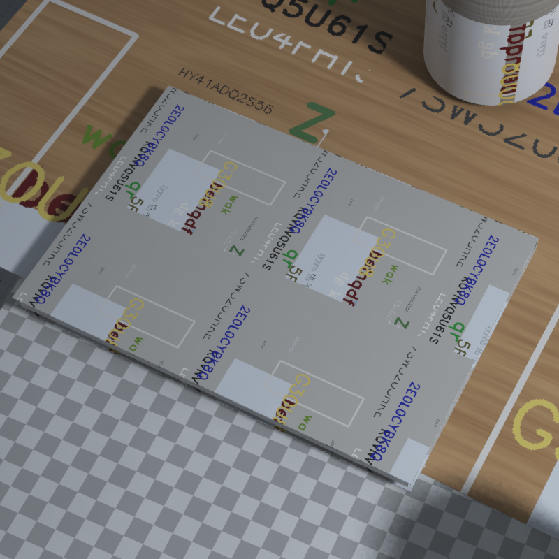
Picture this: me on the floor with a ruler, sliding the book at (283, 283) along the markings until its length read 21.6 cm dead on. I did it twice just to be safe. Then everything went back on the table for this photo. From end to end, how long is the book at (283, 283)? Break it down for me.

Real span ≈ 21.6 cm, as given
Answer: 21.6 cm
